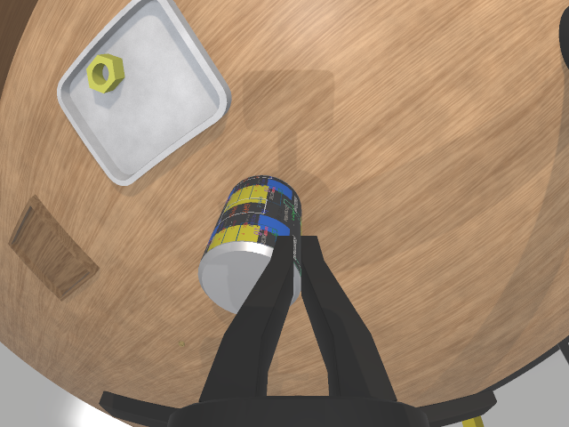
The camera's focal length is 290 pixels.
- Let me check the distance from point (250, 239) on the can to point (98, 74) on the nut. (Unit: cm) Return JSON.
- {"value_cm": 21.4}
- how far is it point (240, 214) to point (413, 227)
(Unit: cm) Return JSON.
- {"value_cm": 19.2}
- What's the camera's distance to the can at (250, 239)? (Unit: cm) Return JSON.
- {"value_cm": 18.1}
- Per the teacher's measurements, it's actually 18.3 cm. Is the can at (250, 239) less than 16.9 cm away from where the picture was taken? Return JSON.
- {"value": false}
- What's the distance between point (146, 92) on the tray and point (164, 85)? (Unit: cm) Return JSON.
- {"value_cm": 2.1}
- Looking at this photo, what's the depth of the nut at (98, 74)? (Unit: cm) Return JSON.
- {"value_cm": 21.3}
